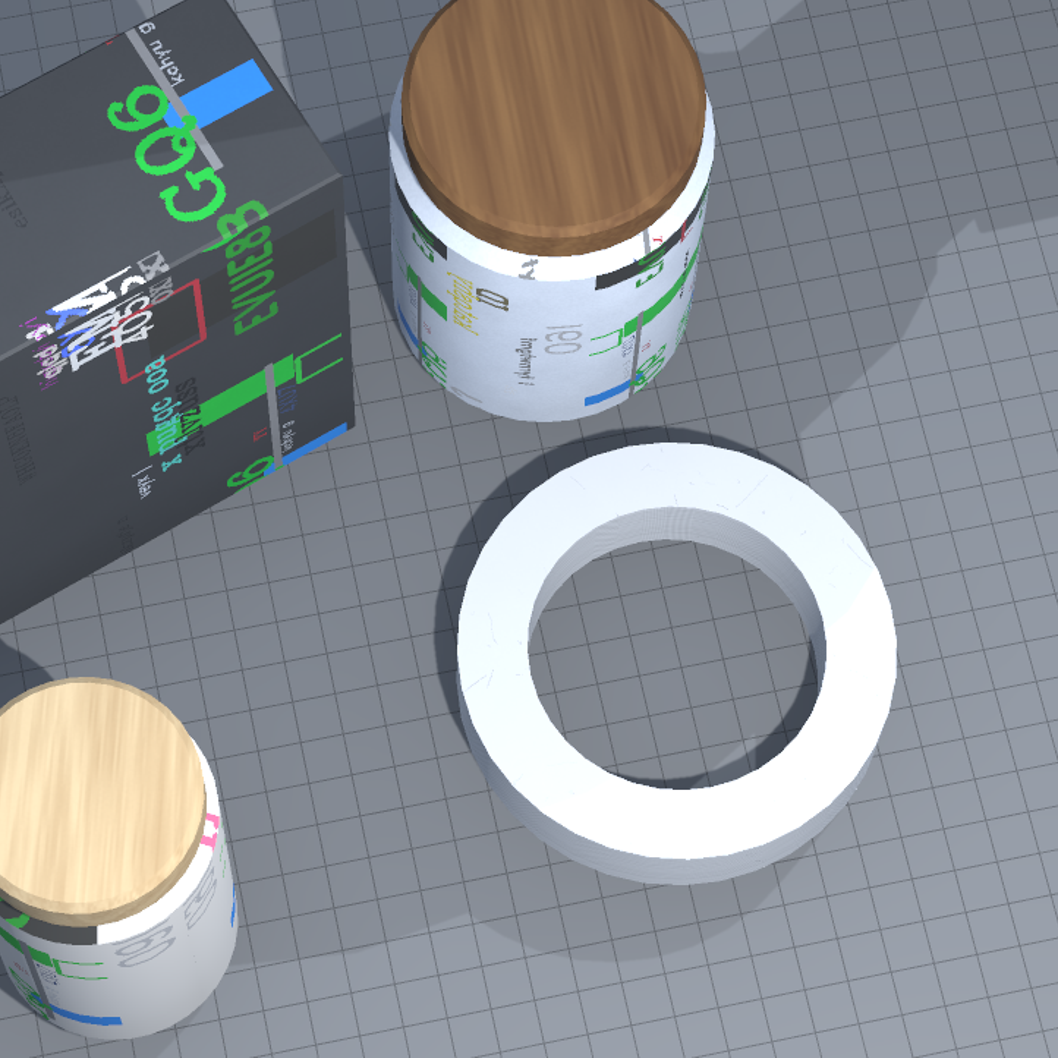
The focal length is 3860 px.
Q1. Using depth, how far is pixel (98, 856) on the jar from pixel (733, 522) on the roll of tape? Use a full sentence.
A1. The Euclidean distance from pixel (98, 856) on the jar to pixel (733, 522) on the roll of tape measures 21.4 centimetres.

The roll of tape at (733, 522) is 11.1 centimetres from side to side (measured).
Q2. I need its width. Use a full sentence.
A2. For the roll of tape at (733, 522), the width is 11.1 centimetres.

